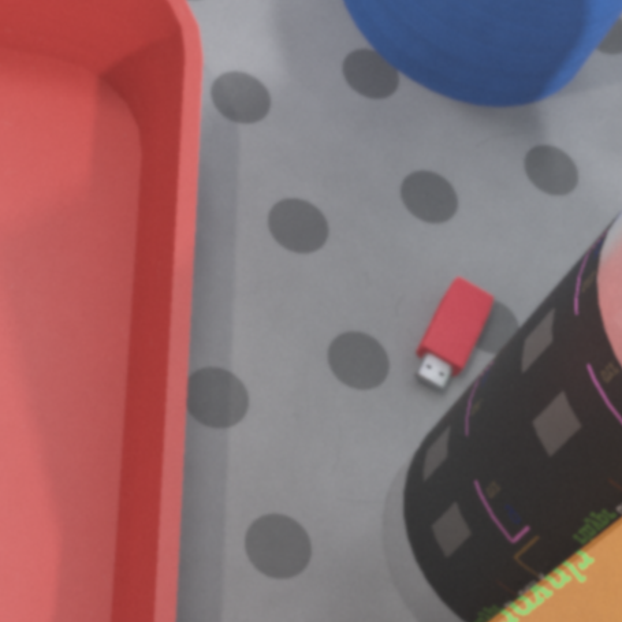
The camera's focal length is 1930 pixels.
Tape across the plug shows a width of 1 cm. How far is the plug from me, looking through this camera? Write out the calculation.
Actual size = 1.0 cm (as stated)
Edges: (429, 323), (473, 345)
Size in the image = √((473 − 429)² + (345 − 323)²) = 49 px
Depth = focal length × actual size / size in the image = 1930 × 1.0 / 49 = 39.4 cm
